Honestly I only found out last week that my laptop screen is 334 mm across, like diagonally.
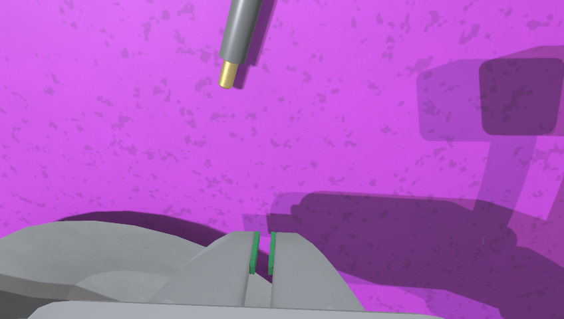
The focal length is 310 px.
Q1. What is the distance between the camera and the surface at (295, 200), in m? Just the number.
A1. 0.145

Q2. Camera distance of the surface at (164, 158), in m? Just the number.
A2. 0.141

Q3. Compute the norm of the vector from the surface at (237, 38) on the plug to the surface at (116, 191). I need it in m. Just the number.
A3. 0.103

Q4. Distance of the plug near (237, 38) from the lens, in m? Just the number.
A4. 0.101

